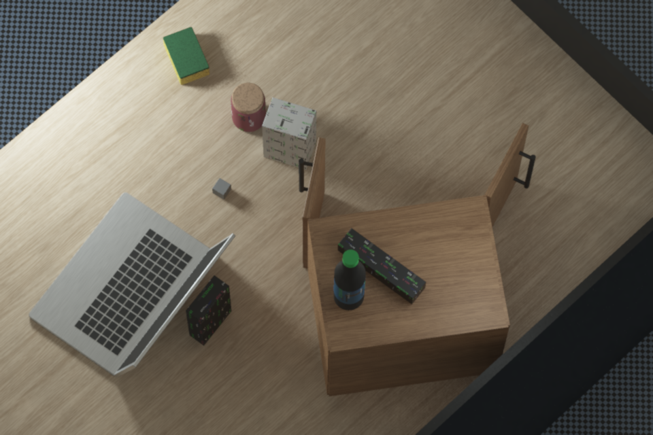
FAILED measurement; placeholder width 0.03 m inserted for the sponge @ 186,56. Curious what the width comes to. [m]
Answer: 0.07 m
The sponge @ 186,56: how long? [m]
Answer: 0.11 m
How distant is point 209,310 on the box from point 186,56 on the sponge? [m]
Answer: 0.63 m
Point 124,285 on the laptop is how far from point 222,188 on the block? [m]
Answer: 0.29 m
